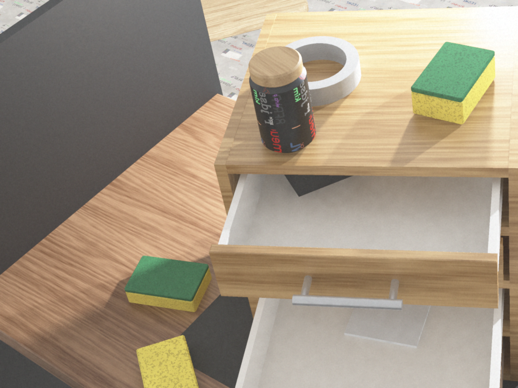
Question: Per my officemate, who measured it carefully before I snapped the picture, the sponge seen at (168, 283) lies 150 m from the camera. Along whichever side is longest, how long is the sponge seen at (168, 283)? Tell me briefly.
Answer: About 11.1 centimeters, I think.

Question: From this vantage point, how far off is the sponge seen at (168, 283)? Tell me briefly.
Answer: Roughly 147.5 centimeters. The 150 m figure must have the wrong number or unit.

